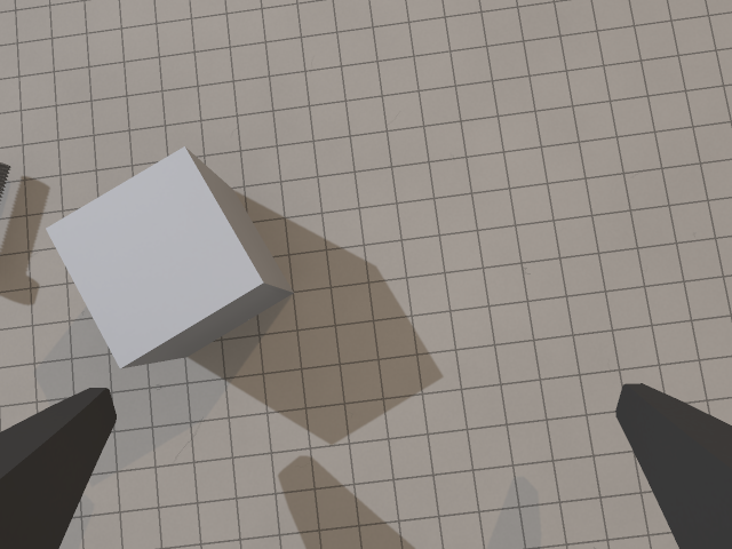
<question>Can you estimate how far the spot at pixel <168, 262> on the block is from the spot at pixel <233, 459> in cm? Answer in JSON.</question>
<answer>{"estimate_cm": 5.7}</answer>
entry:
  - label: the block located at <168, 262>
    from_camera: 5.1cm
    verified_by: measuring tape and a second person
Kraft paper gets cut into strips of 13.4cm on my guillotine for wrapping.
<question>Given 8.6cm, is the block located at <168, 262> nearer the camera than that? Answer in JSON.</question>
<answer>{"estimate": true}</answer>
